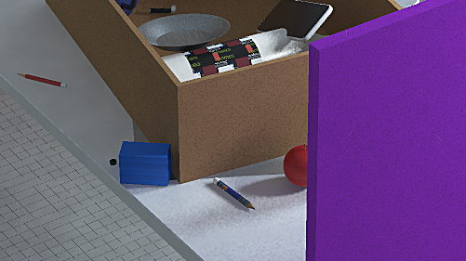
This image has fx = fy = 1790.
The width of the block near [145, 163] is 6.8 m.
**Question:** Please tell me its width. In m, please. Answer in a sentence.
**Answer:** That 6.8 m doesn't fit this picture. I'd estimate 0.07 m.

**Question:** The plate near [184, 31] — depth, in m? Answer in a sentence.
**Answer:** It's 2.86 m away.

